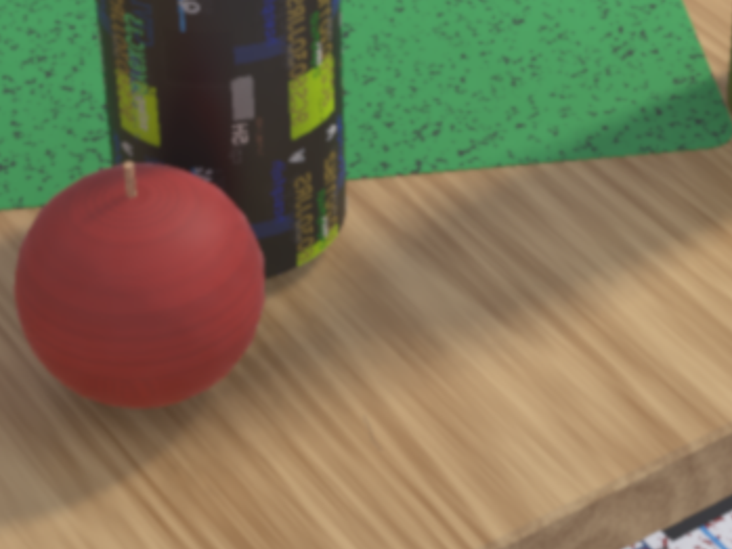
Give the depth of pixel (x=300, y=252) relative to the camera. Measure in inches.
28.7 inches
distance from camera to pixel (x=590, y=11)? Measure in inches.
33.3 inches
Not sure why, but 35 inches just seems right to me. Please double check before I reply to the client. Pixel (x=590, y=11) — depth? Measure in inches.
33.3 inches
